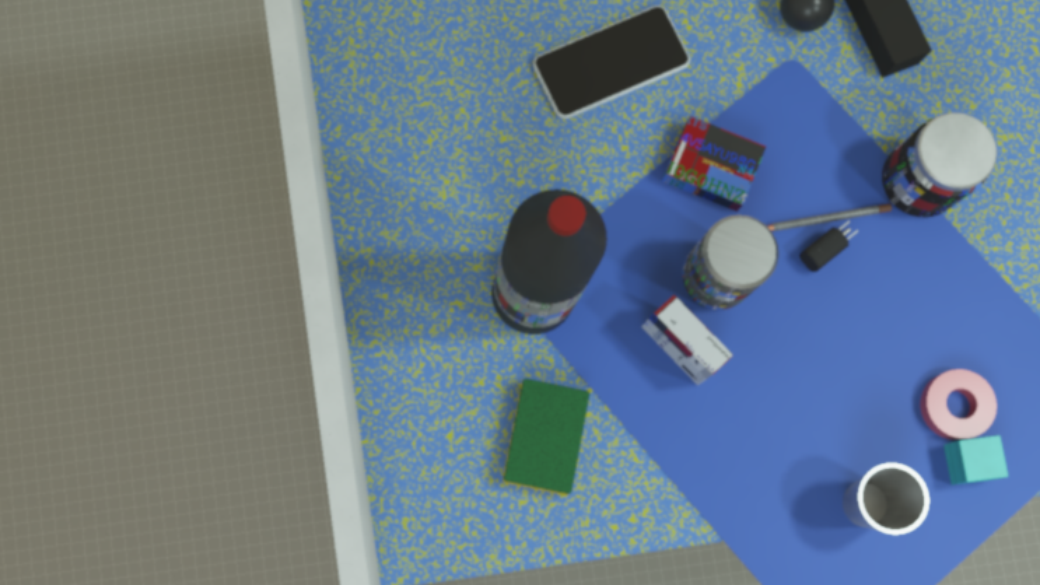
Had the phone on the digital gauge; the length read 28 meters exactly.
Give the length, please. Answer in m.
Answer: About 0.16 meters, going by the photo. Is 28 meters a typo?
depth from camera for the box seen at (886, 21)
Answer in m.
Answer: ~1.46 meters
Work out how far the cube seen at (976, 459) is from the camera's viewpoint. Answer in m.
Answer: ~1.37 meters
